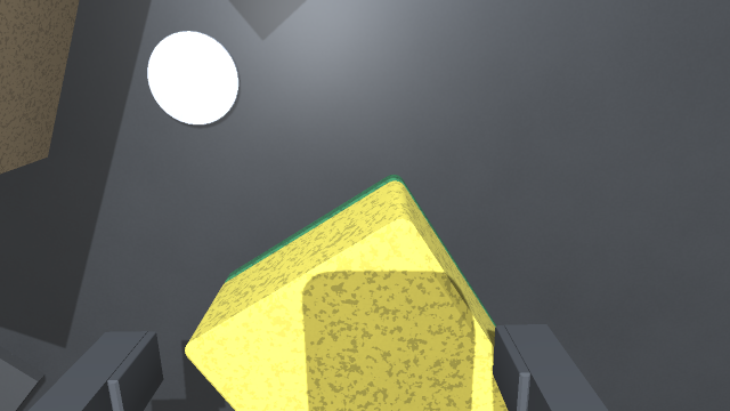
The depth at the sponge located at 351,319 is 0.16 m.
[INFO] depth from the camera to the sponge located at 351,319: 0.16 m.
